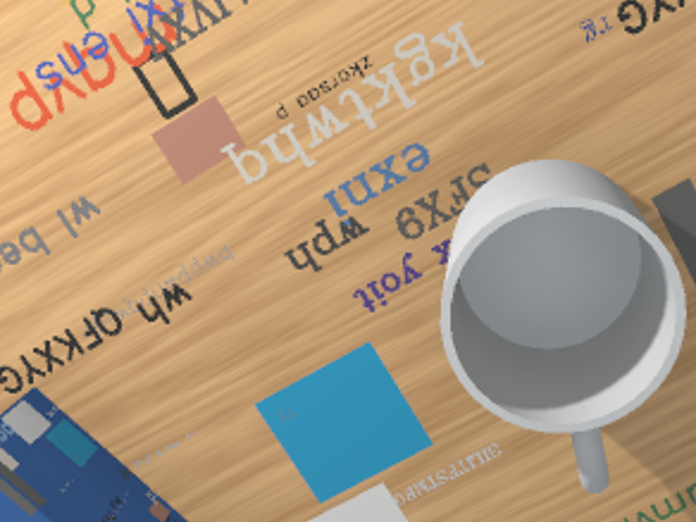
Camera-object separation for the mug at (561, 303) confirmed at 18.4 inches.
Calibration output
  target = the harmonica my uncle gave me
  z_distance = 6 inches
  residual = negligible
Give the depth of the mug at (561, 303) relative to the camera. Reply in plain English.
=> The mug at (561, 303) has a depth from the camera of 18.4 inches.
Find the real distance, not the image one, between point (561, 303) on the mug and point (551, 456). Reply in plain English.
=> Point (561, 303) on the mug and point (551, 456) are 3 inches apart.
